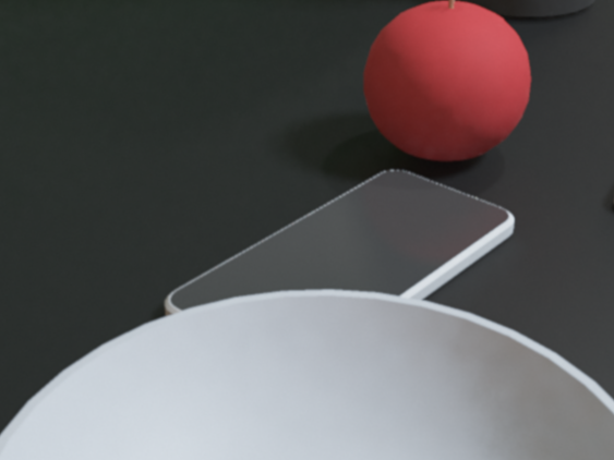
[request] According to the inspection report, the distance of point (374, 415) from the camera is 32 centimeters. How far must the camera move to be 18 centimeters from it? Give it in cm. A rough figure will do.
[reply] 14 centimeters
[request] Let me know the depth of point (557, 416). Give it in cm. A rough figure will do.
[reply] 29 centimeters
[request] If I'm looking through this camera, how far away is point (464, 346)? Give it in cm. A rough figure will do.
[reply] 32 centimeters
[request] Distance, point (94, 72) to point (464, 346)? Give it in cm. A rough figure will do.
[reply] 36 centimeters
